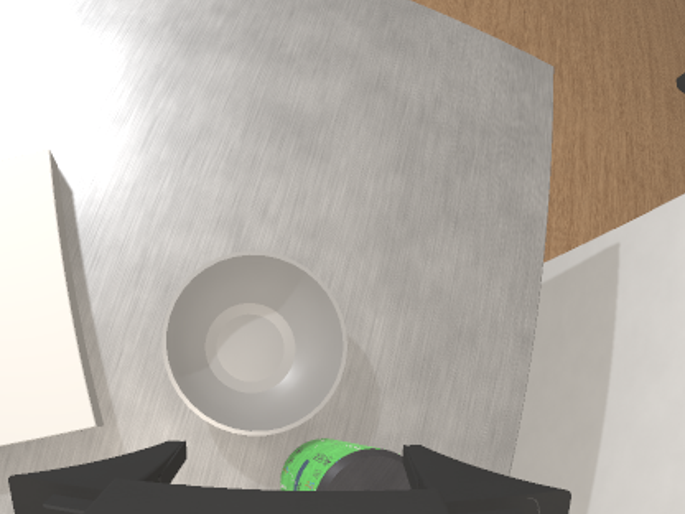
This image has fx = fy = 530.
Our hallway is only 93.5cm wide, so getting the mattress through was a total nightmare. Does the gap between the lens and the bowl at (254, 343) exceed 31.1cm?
Yes
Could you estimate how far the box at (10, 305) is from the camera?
32.2cm
